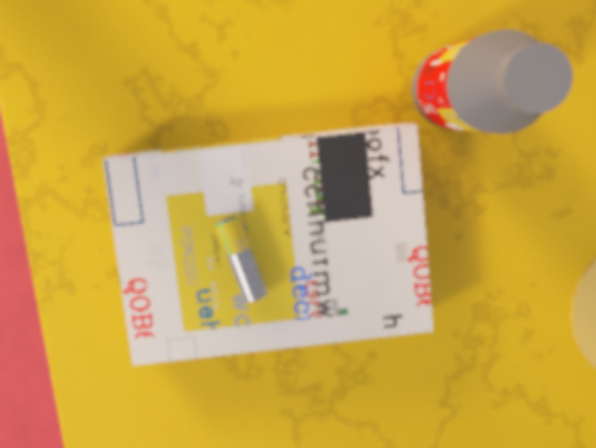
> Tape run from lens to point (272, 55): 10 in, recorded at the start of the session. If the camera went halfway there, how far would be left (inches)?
5 in
